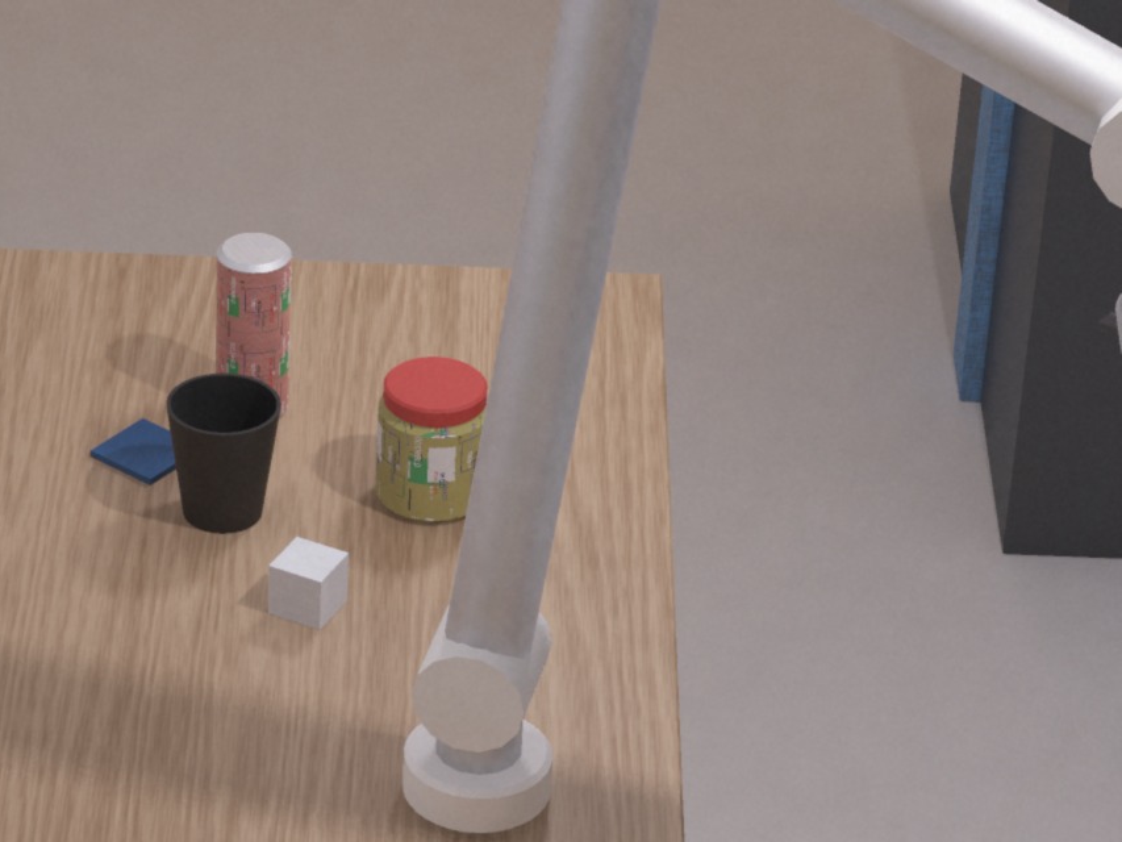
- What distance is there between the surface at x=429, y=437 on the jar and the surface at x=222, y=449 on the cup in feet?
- 0.5 feet.
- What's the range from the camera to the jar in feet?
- 10.5 feet.
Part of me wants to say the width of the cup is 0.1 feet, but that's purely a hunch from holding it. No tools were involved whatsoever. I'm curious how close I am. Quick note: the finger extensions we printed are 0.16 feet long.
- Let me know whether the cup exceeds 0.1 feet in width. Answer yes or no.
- Yes.
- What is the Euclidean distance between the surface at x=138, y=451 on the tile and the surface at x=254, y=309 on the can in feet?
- 0.4 feet.
